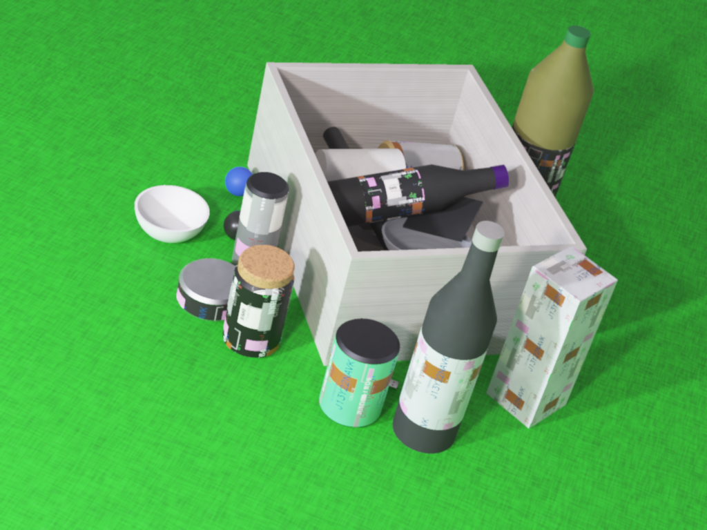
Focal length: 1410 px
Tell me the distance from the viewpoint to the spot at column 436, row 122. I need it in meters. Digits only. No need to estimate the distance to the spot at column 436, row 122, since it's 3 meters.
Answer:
3
